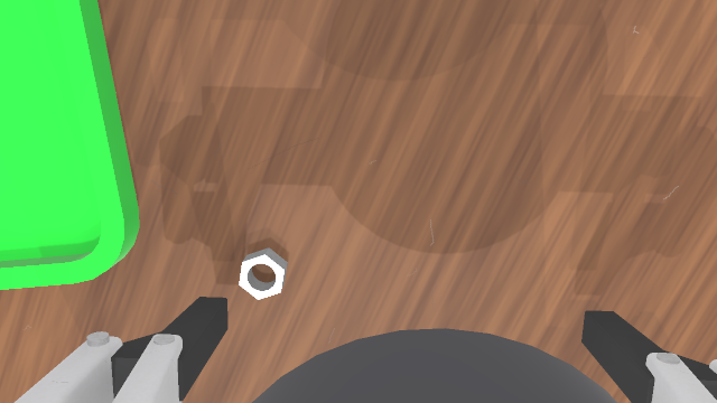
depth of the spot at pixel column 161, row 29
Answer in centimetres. 15.5
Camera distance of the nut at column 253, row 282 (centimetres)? 16.8
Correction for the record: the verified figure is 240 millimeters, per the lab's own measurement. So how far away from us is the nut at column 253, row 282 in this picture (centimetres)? 24
